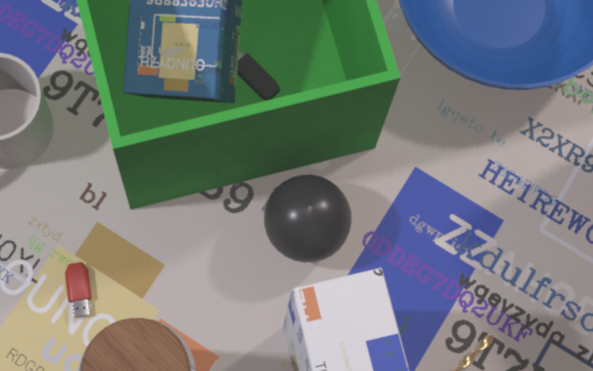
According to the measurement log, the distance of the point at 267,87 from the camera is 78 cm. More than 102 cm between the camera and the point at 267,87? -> No.
